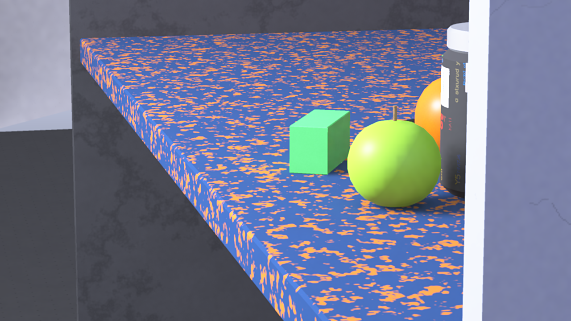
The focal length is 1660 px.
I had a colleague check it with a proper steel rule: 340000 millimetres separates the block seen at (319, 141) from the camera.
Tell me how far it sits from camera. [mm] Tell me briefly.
It looks closer to 1191 millimetres, so I'd double-check that 340000 millimetres.

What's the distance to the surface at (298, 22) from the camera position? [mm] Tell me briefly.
The depth is 2035 millimetres.

